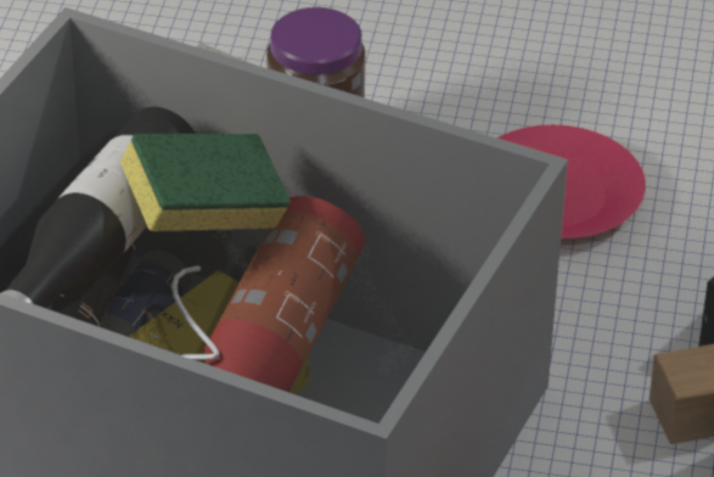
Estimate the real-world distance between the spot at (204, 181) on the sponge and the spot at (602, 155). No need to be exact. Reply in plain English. ~0.4 m
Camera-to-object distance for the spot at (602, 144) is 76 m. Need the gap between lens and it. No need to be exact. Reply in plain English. That 76 m doesn't fit this picture. I'd estimate 2.3 m.
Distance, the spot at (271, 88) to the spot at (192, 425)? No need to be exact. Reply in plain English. Roughly 0.3 m in a straight line.
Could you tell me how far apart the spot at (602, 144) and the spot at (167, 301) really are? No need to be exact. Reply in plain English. Around 0.4 m.
